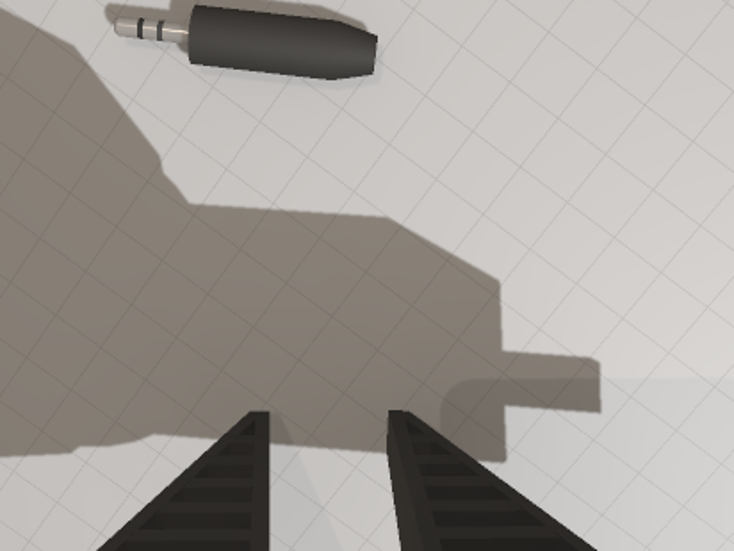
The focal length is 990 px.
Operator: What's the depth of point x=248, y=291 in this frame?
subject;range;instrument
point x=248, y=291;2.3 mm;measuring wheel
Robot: 2.3 mm can't be right. It looks like about 186 mm.
